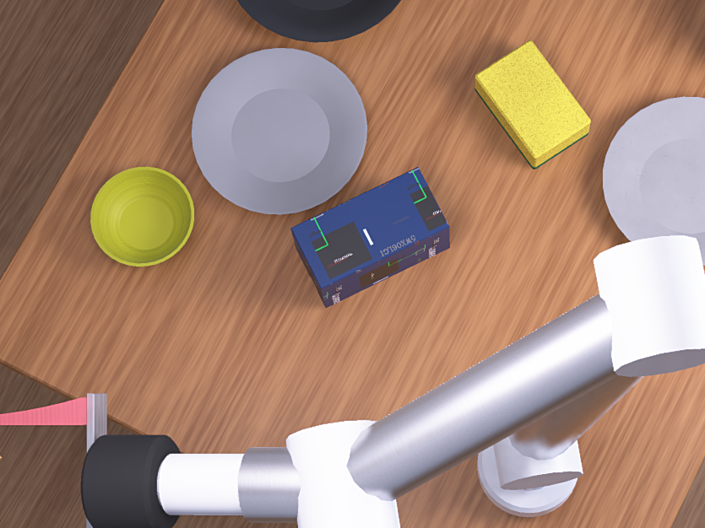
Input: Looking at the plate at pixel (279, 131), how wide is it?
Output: It's about 0.17 meters across.
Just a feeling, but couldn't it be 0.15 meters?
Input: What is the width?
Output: Around 0.17 meters, I'd say.
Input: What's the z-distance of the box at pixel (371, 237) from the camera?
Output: It's 1.97 meters away.
